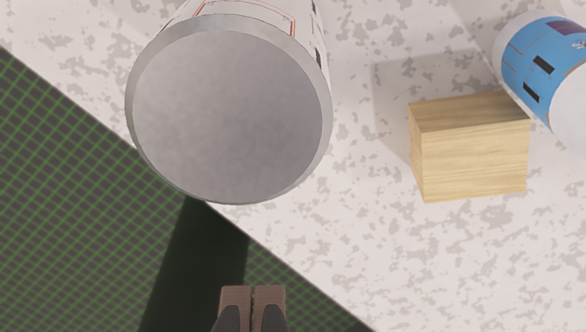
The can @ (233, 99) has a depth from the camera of 17.1 centimeters.
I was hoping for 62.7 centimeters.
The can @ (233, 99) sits 17.1 centimeters from the camera.
